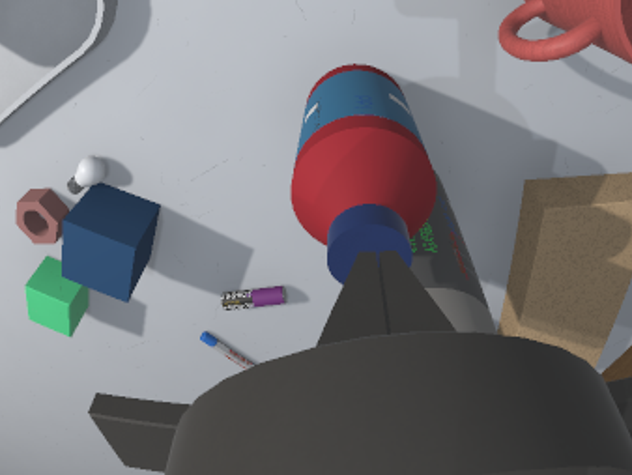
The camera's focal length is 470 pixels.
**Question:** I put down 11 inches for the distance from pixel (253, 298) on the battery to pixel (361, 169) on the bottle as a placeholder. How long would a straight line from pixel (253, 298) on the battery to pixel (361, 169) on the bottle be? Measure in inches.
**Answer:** 8.2 inches or so.

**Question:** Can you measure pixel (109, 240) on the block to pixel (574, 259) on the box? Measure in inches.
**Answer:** My estimate is 12.3 inches.

